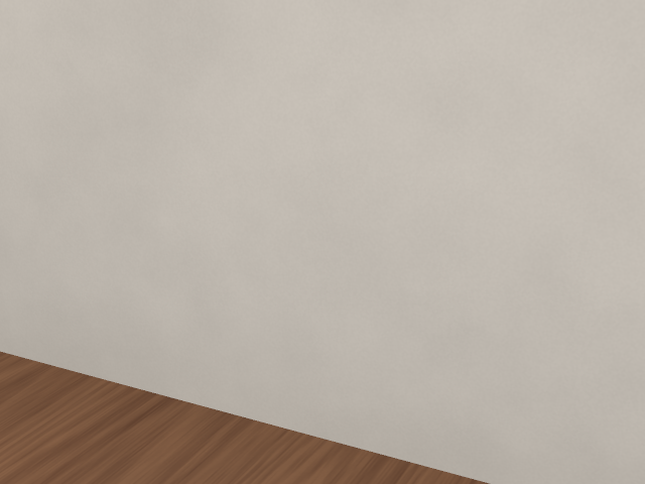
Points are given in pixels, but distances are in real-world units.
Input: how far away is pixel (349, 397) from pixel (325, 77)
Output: 0.091m
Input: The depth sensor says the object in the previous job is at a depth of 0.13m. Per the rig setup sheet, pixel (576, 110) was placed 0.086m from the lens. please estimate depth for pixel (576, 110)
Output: 0.086m
